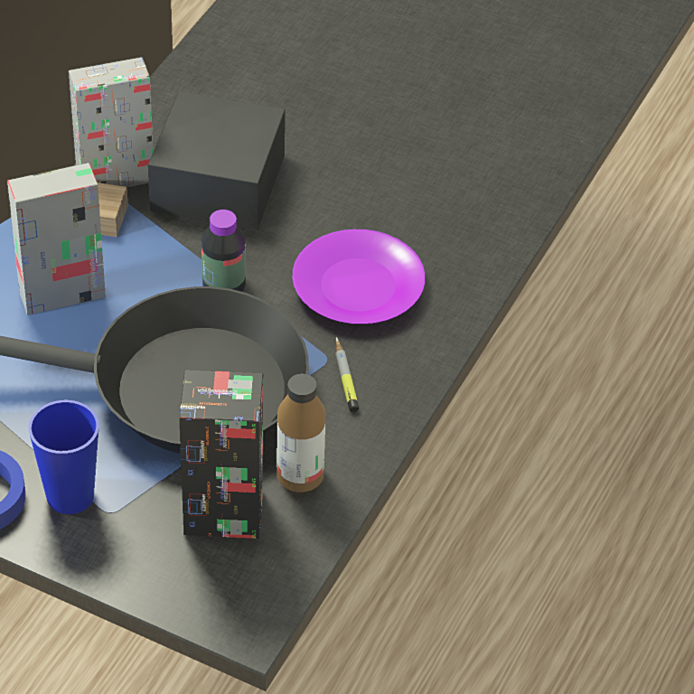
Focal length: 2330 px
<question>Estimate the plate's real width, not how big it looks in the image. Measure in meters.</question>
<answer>around 0.15 m</answer>
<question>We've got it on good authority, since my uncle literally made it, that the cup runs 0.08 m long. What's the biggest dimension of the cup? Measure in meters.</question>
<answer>0.08 m</answer>
